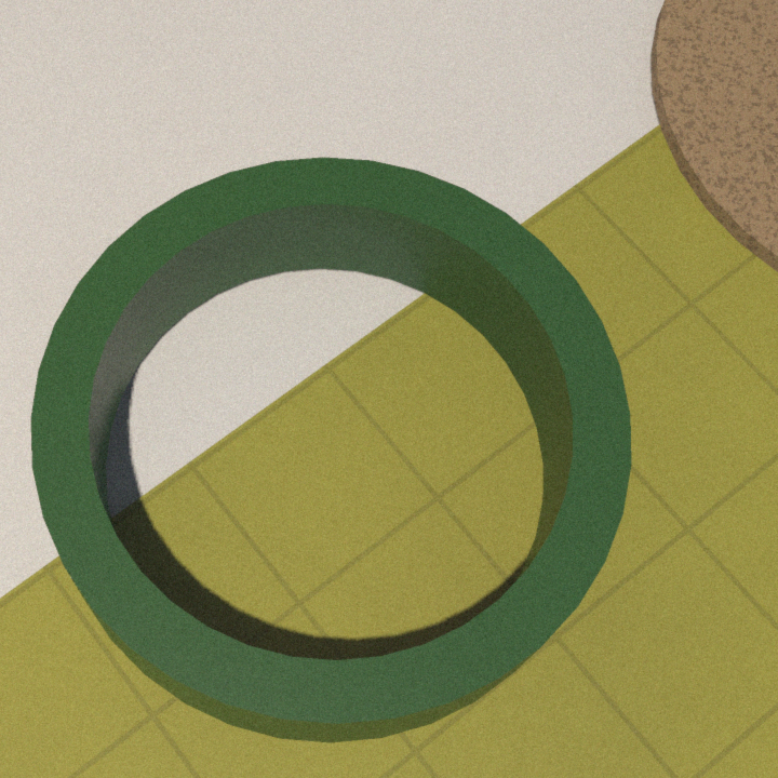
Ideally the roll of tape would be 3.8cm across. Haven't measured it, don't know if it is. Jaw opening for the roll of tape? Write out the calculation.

Depth ≈ 20.5 cm
Opposite edges: (85, 598), (581, 288)
Apparent size = √((581 − 85)² + (598 − 288)²) = 585 px
Focal length ≈ 1310 px
True size = depth × apparent size ÷ focal length = 20.5 × 585 ÷ 1310 = 9.2 cm
